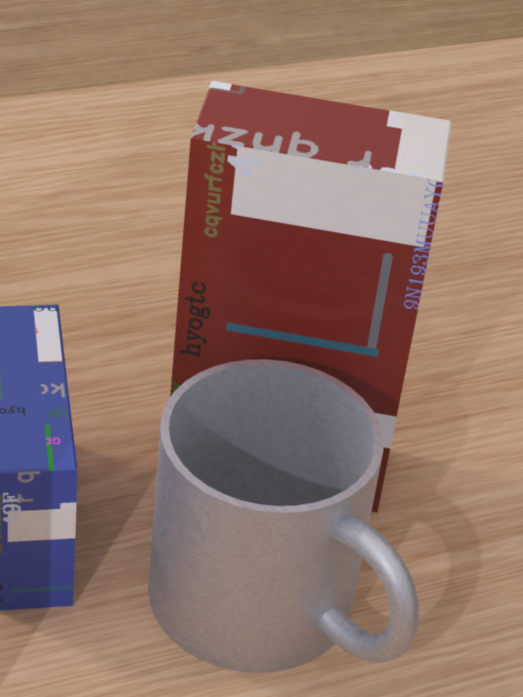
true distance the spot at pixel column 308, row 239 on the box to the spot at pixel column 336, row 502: 97 mm.
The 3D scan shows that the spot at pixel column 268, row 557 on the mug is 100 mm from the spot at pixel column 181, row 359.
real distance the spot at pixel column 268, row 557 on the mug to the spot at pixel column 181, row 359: 100 mm.
